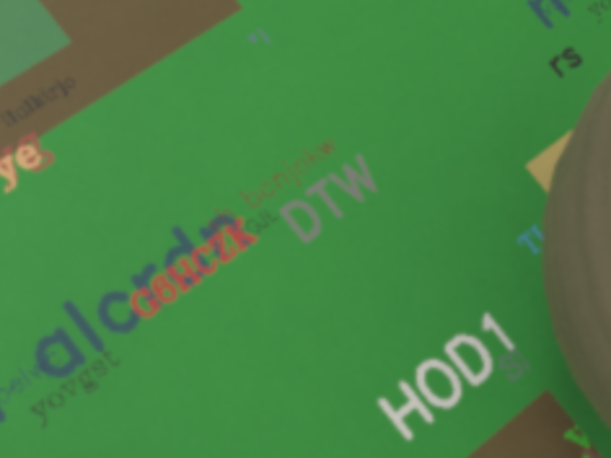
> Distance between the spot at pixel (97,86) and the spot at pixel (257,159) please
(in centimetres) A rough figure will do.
2cm
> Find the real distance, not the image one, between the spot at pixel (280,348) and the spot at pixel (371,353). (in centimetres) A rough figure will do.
1cm
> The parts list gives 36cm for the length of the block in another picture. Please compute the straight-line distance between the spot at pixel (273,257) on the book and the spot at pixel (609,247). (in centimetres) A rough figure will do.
4cm
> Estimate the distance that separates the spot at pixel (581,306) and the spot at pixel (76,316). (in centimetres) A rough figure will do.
5cm
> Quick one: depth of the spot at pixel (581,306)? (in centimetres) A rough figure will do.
11cm
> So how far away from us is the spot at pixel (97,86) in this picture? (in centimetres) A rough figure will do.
13cm
